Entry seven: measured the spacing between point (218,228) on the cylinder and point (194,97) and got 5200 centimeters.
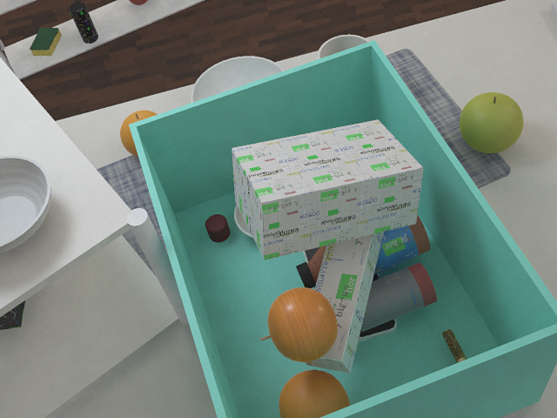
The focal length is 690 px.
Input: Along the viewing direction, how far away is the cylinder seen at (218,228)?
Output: 85.5 centimeters
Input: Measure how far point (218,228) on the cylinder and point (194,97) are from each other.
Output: 5200 centimeters can't be right. It looks like about 23.9 centimeters.
